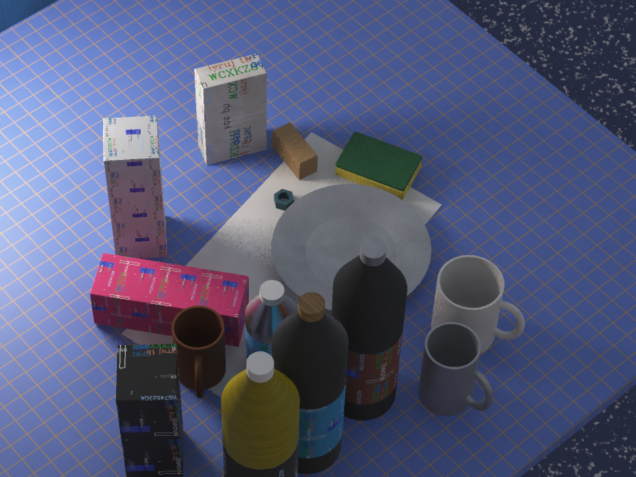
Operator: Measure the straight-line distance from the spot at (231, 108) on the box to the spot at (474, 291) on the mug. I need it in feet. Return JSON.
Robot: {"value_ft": 1.4}
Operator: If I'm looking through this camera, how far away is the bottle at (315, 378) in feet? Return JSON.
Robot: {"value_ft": 6.4}
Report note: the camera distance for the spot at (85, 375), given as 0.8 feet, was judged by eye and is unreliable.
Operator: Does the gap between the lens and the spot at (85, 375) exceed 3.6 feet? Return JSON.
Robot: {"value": true}
